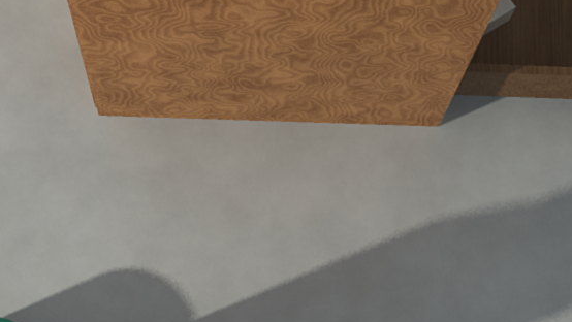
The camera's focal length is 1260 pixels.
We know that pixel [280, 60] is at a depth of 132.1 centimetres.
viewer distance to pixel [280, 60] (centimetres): 132.1
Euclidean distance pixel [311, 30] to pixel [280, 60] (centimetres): 8.3
